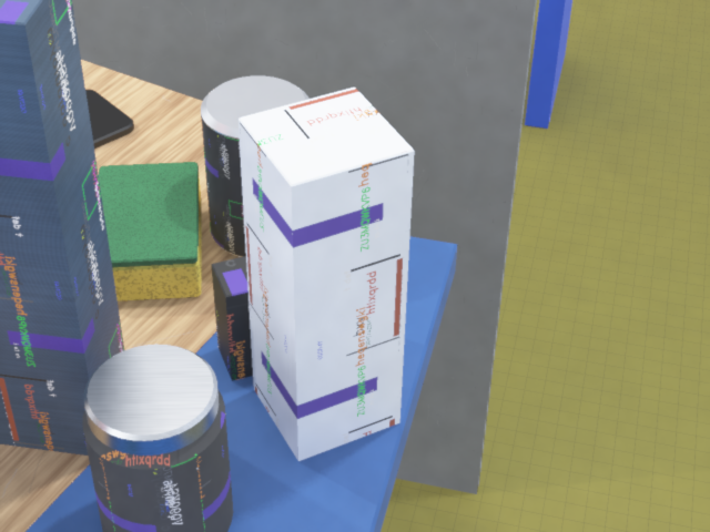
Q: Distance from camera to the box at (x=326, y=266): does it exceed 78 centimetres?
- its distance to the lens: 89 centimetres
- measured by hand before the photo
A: yes
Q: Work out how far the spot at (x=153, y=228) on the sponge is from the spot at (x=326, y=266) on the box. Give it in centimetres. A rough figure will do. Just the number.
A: 31
